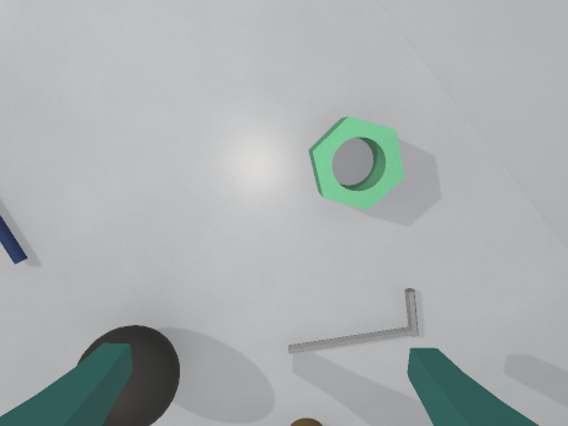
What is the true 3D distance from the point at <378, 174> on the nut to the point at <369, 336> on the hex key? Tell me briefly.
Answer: That's roughly 2.5in.
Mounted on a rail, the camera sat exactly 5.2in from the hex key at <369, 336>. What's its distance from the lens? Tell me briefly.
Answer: Based on your figure, 5.2in.
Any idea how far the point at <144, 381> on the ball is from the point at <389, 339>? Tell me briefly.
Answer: Straight line: 3.5in.
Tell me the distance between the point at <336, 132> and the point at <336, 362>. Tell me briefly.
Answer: Straight line: 3.5in.
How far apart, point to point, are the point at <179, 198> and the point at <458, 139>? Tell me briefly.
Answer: 3.9in
